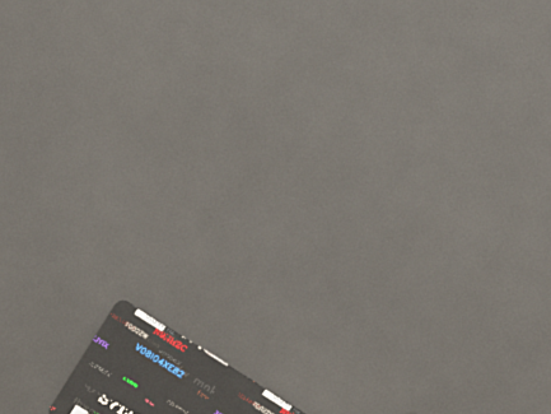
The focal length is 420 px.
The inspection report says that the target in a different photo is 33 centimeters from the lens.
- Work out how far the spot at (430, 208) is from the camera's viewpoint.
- About 13.5 centimeters.
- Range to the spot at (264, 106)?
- I'd say 13.5 centimeters.
